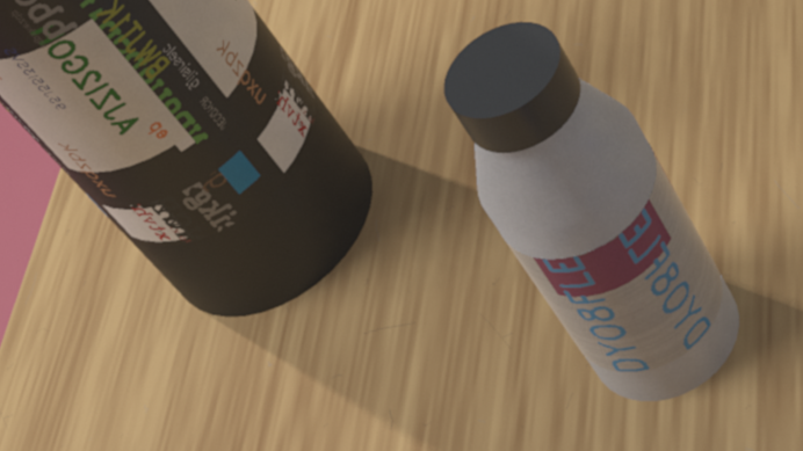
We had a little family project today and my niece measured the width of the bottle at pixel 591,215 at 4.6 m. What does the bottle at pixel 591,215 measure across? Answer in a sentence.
Roughly 0.042 m. The 4.6 m figure must have the wrong number or unit.
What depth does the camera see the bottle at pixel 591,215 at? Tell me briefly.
0.42 m, roughly.
